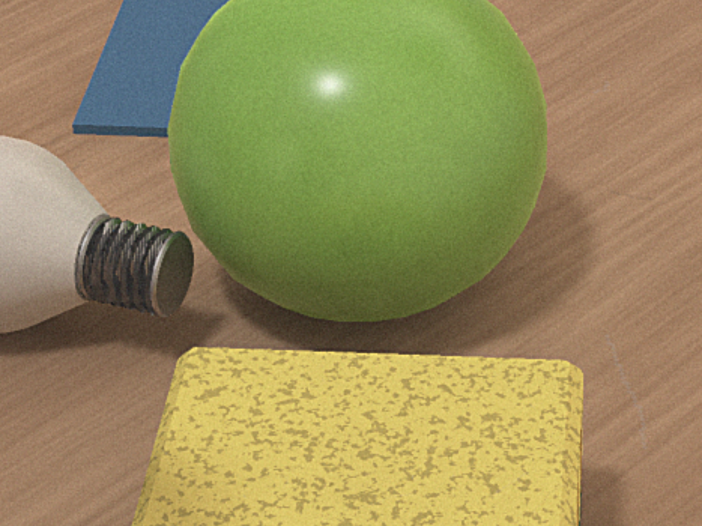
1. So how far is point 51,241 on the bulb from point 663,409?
98 mm
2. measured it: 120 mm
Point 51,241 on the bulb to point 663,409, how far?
120 mm
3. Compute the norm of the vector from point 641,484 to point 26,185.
129 mm
